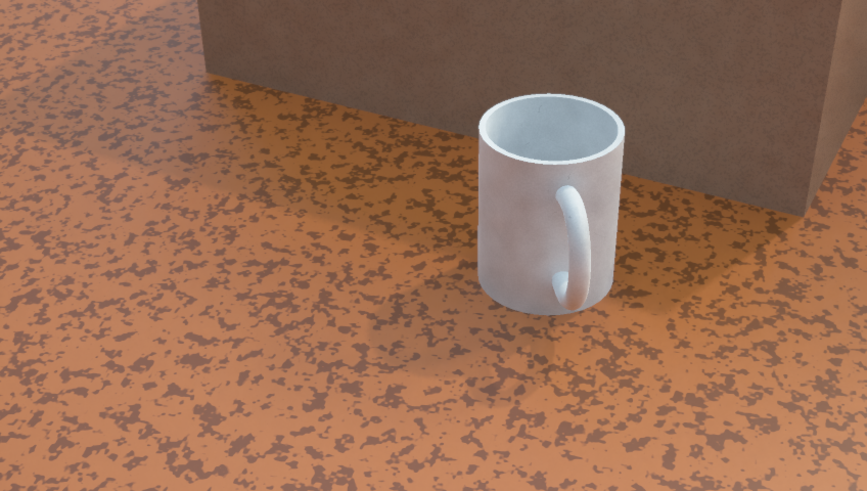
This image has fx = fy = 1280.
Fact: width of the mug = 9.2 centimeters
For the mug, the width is 9.2 centimeters.
